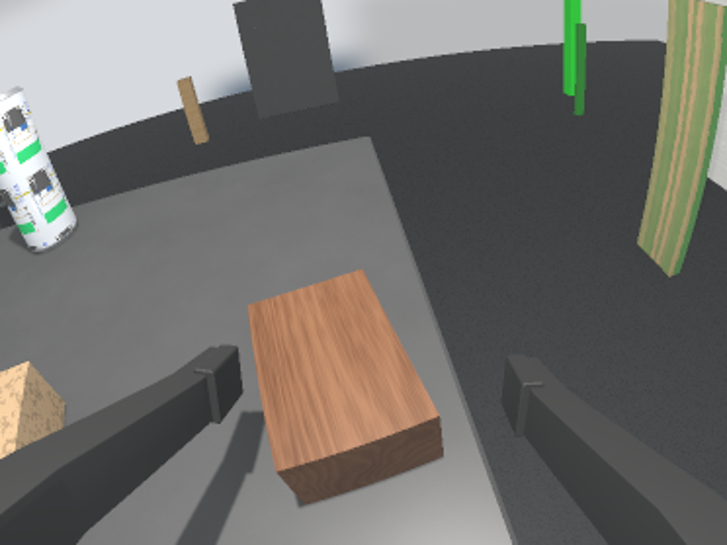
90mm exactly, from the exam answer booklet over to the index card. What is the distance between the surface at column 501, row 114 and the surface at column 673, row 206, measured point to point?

1654mm

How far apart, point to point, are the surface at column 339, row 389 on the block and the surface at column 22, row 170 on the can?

It's about 311mm.

